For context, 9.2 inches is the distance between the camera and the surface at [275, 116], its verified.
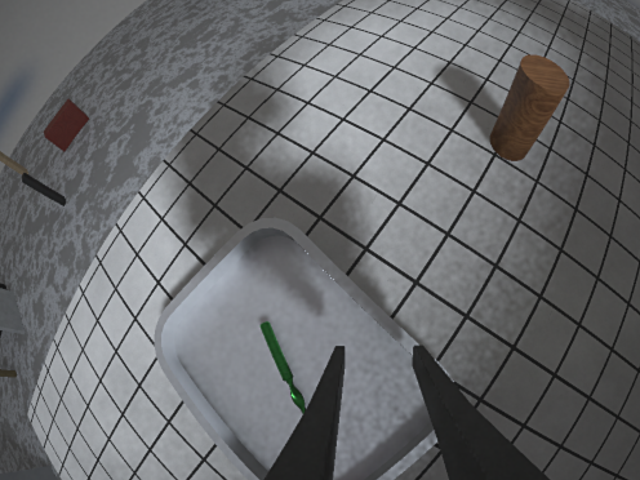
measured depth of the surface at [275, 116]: 9.2 inches
